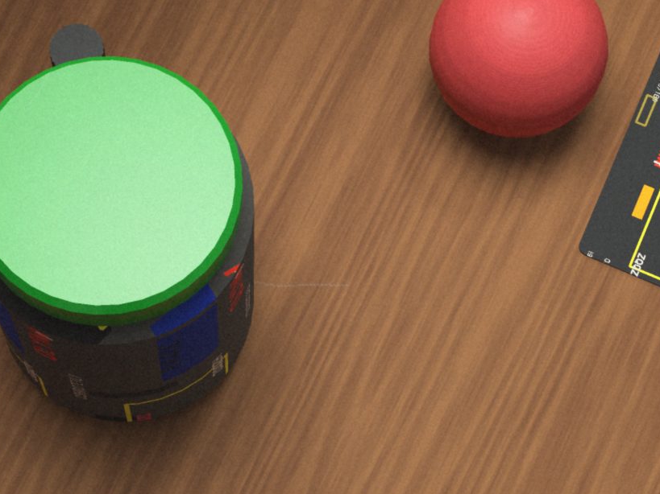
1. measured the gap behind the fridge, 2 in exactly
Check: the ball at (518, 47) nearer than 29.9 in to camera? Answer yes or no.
yes
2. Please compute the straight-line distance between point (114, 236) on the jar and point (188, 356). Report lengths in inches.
2.4 in
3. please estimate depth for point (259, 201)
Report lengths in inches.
27.4 in
